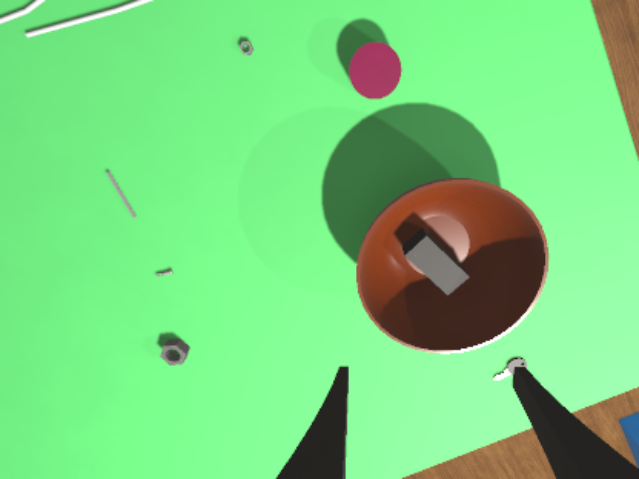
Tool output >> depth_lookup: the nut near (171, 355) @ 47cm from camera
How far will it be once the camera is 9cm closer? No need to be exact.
38cm
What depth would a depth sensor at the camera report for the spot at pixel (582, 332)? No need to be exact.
Approximately 43cm
